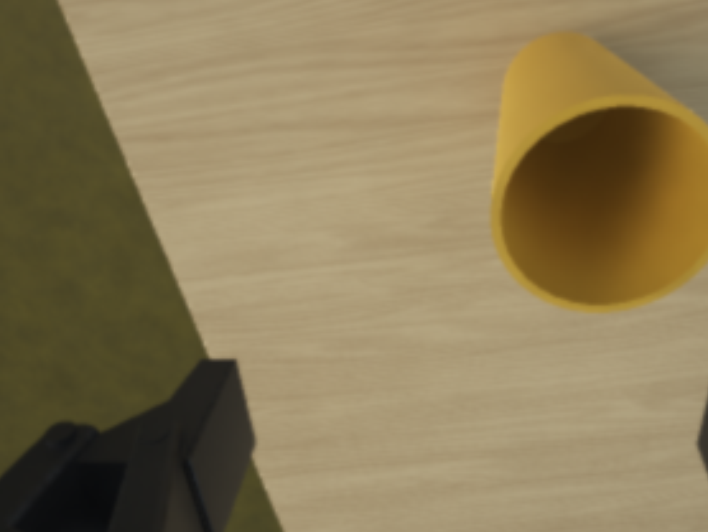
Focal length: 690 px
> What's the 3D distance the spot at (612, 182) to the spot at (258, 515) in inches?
Somewhere around 68 in.
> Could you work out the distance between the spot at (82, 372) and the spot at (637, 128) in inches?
Straight line: 60.8 in.
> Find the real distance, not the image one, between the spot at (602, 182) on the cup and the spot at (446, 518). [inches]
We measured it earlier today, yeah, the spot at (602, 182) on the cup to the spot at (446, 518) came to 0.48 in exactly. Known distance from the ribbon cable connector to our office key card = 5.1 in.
About 10.6 in, going by the photo. Is 0.48 in a typo?
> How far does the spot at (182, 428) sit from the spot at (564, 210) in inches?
Roughly 7 in.
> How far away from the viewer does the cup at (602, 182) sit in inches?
Somewhere near 10.1 in.
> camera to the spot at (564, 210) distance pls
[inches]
It's roughly 9.8 in from the lens.
